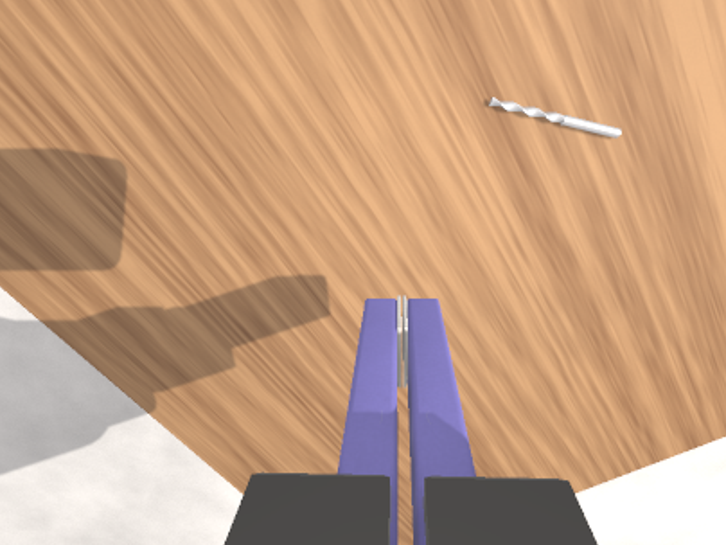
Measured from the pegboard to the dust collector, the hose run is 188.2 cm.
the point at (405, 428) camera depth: 19.2 cm
